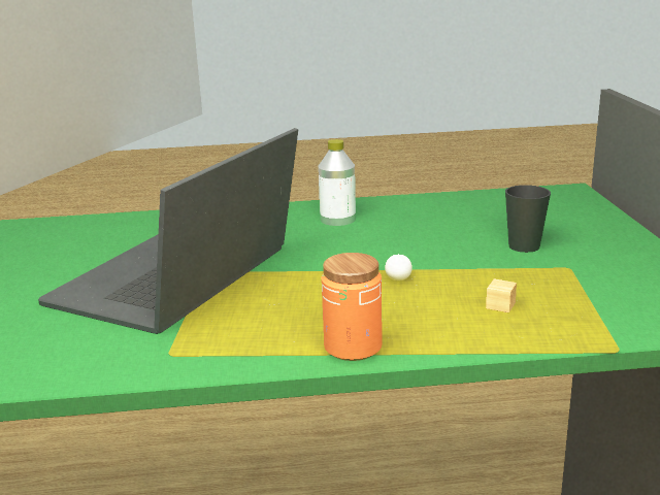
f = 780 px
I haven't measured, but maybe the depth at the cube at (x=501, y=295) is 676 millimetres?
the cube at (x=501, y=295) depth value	1126 millimetres.
